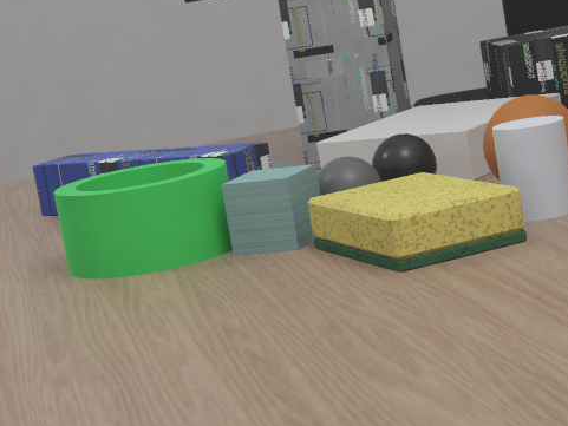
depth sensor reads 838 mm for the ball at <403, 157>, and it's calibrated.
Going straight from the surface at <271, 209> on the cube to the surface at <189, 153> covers 165 mm.
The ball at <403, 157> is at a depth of 838 mm.
